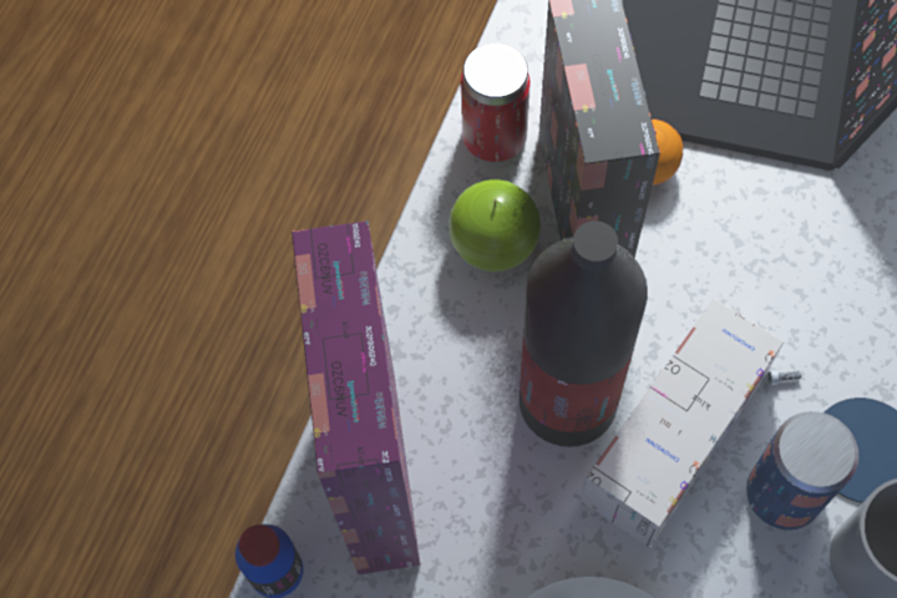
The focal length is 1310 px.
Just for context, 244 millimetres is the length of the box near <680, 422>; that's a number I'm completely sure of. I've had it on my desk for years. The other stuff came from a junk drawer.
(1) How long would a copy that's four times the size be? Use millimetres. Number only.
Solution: 976
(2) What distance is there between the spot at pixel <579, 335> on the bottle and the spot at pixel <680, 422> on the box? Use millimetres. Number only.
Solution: 232
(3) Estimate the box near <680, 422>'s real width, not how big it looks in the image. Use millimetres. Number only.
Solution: 85
